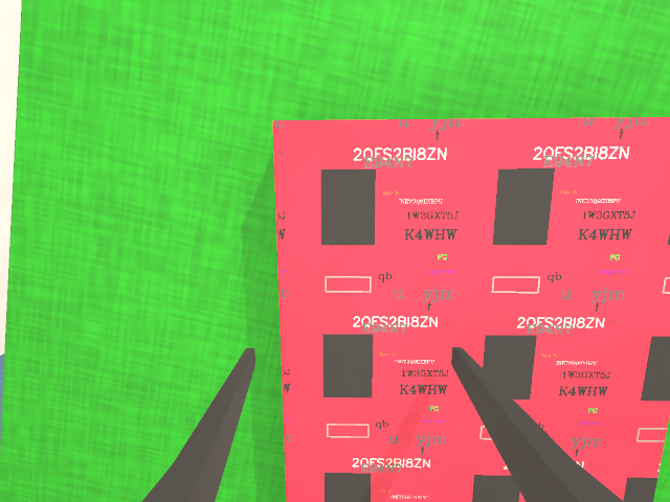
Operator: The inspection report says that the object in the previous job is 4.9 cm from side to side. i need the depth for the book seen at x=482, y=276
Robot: Approximately 13.5 cm.
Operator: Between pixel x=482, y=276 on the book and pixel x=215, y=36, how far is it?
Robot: Approximately 12.9 cm.
